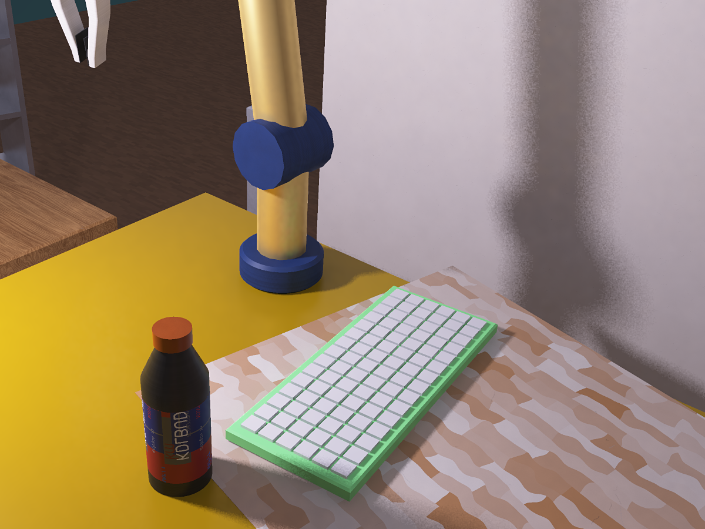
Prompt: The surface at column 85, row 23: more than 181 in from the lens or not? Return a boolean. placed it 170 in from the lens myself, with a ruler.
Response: False

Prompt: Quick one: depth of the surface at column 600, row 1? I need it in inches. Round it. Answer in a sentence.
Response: The camera is 33 in from the surface at column 600, row 1.

